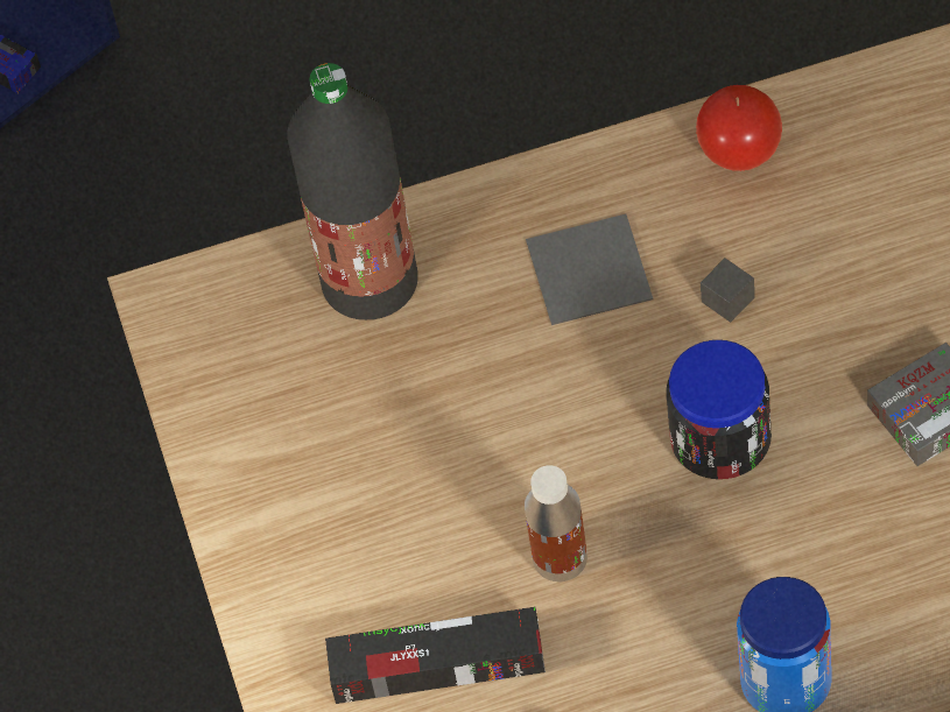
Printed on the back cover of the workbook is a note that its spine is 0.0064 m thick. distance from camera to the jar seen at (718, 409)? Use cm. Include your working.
Physical size ≈ 12.2 cm
Edges: (714, 341), (722, 478)
Size in the image = √((722 - 714)² + (478 - 341)²) = 137 px
Focal length ≈ 3980 px
Distance = focal length · physical size / size in the image = 3980 · 12.2 / 137 = 354.4 cm
